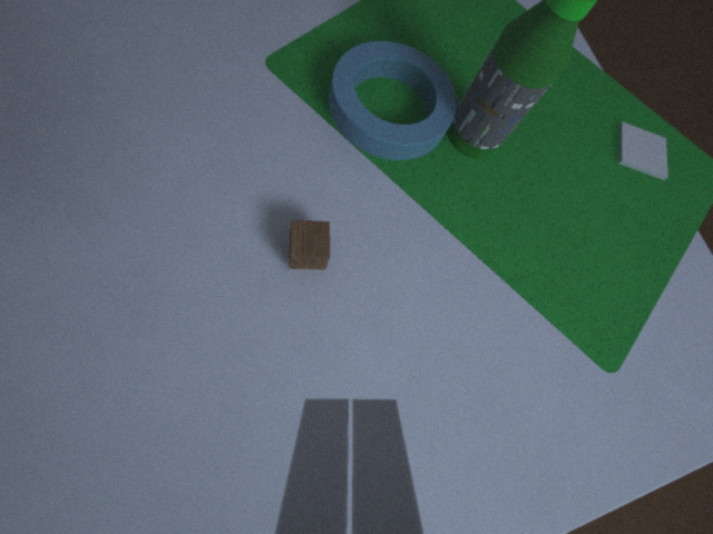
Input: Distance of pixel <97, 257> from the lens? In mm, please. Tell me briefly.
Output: I'd estimate 292 millimeters.
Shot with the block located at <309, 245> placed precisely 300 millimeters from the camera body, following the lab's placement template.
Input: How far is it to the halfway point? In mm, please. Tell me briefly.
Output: That would be 150 millimeters.
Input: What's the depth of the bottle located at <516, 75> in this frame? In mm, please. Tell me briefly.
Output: It's 307 millimeters away.
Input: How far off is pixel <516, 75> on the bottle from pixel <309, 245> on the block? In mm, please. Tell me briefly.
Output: Straight line: 197 millimeters.
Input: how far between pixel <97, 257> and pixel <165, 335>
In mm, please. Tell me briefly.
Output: I get 75 millimeters.
